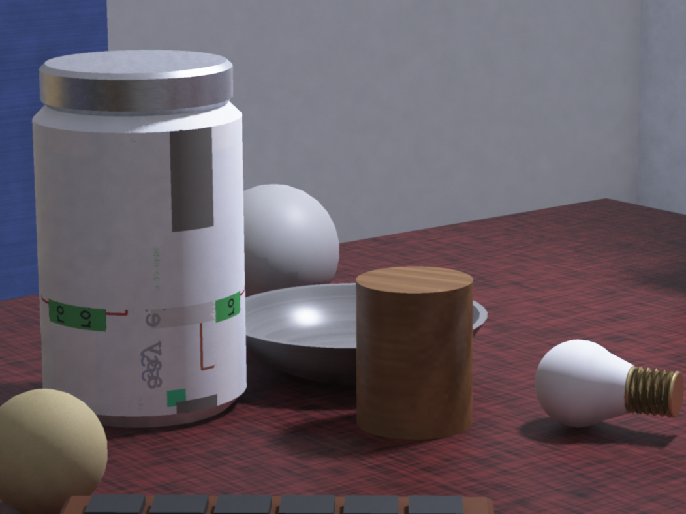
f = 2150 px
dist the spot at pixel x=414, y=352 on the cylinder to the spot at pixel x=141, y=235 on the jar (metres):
0.104
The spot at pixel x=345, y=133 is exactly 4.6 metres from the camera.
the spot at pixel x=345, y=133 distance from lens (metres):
4.6
